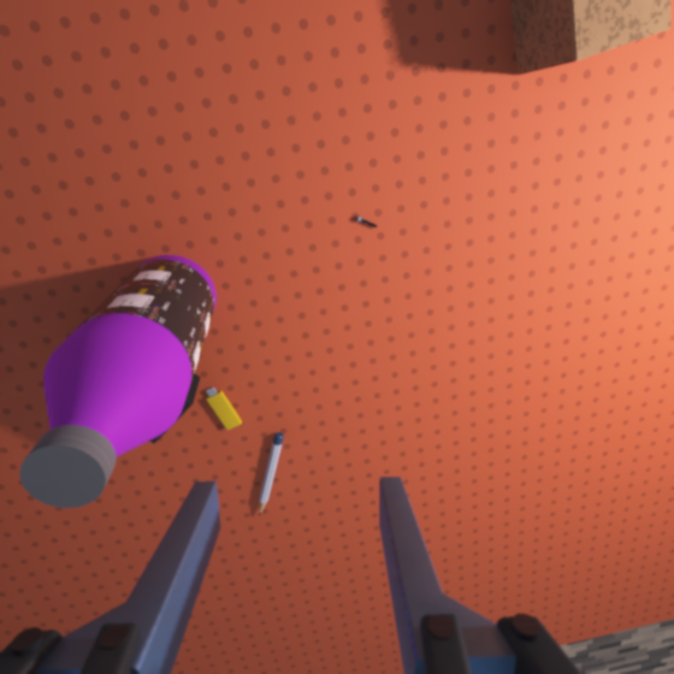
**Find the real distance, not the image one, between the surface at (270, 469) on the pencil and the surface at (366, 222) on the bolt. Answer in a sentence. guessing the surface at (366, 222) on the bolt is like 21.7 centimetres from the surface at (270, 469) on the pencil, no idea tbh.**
They're about 25 centimetres apart.

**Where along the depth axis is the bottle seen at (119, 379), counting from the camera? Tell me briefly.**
Around 20.4 centimetres.

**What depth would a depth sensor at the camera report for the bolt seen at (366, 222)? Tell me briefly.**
36.1 centimetres or so.

